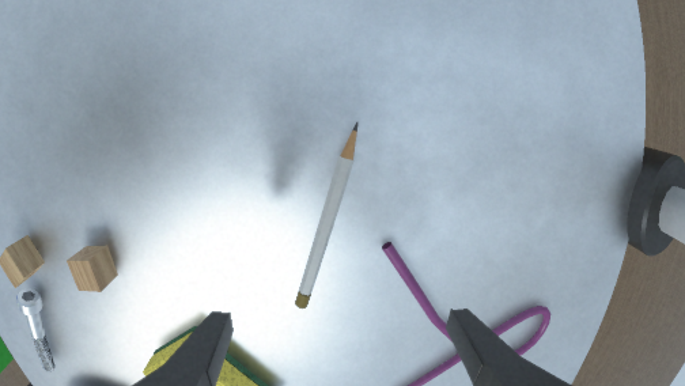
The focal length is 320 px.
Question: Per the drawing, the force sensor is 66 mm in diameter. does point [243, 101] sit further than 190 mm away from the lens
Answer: No.

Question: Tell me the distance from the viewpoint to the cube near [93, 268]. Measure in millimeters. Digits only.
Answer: 146

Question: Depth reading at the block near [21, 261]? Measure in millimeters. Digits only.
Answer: 142

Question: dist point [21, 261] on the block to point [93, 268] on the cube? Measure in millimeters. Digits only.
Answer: 86

